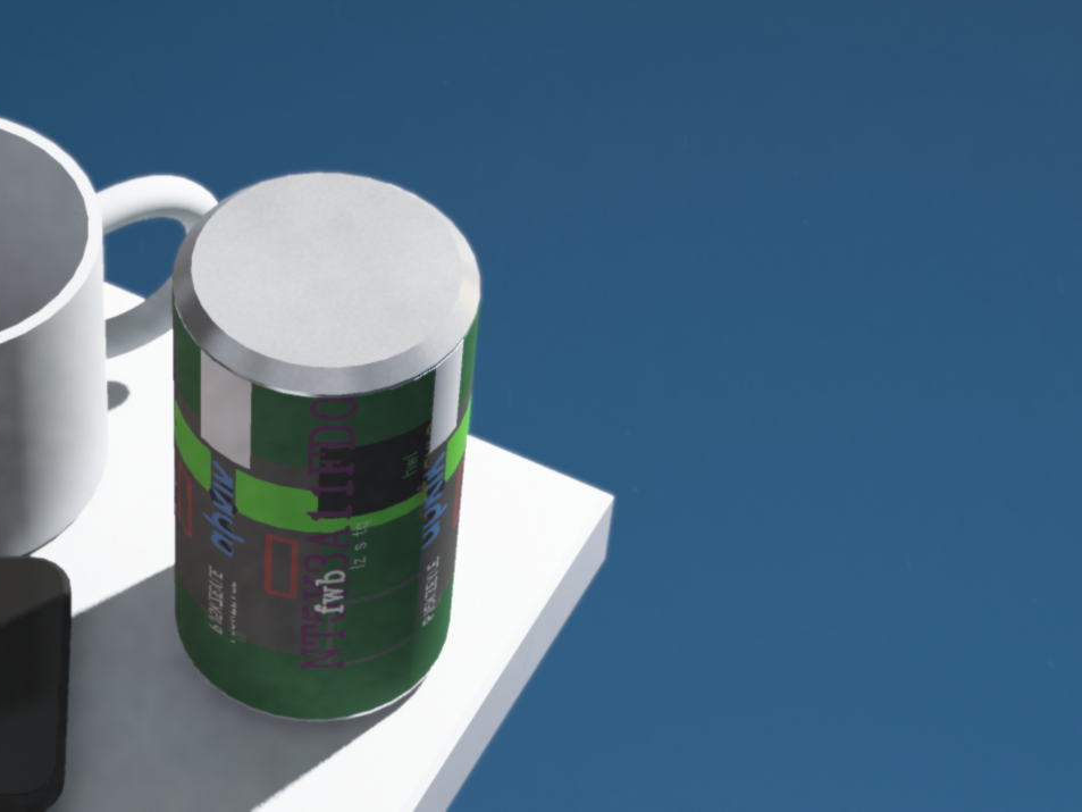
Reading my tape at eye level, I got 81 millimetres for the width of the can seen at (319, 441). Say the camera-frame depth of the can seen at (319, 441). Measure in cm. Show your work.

Physical size ≈ 8.1 cm (given)
Opposite edges: (174, 447), (466, 447)
Size in the image = 466 − 174 = 292 px
Focal length ≈ 3290 px
Depth = focal length × physical size ÷ size in the image = 3290 × 8.1 ÷ 292 = 91.3 cm
